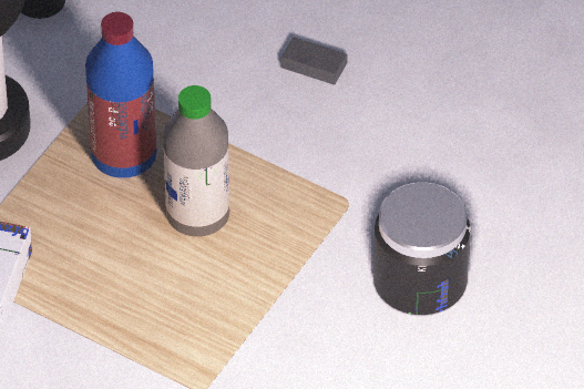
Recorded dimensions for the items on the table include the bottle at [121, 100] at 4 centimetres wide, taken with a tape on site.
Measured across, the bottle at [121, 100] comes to 4 centimetres.
